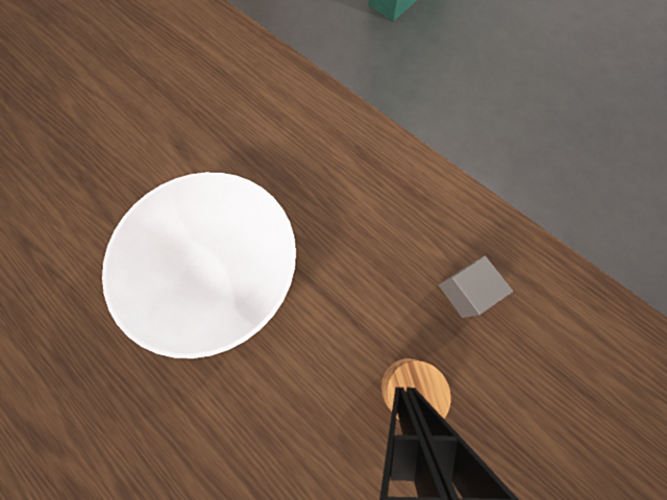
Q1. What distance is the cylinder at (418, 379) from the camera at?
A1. 8.7 inches

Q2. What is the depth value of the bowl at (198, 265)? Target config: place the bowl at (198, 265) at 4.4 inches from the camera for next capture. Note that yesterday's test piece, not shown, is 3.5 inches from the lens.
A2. 10.7 inches

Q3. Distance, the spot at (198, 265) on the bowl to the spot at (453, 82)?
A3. 55.9 inches

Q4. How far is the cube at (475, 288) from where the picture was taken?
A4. 9.3 inches

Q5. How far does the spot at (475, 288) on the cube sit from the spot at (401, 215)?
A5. 3.7 inches

